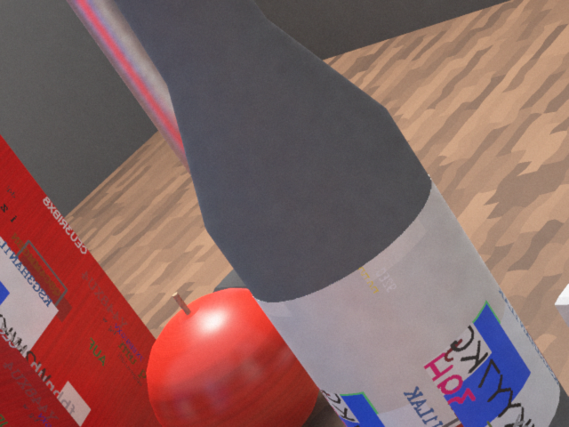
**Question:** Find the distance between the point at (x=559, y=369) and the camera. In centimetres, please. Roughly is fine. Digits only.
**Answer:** 45

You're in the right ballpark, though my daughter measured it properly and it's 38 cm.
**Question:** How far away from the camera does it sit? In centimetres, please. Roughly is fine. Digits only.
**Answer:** 38

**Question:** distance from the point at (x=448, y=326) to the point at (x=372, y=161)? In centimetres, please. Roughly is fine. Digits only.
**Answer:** 4

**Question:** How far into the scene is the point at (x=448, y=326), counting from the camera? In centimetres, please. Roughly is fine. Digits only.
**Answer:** 28

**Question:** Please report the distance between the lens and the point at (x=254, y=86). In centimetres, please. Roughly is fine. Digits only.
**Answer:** 27

